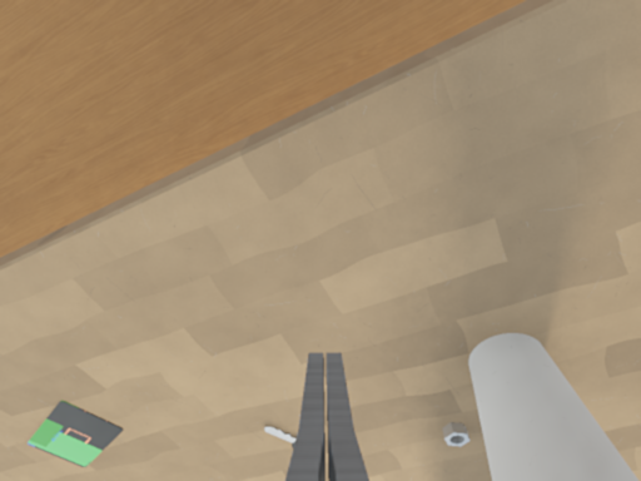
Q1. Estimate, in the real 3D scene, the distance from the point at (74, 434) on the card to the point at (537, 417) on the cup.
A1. Approximately 349mm

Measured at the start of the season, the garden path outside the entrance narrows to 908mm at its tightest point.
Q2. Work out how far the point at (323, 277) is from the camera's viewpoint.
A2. Approximately 223mm

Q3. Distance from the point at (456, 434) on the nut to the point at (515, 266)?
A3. Approximately 144mm

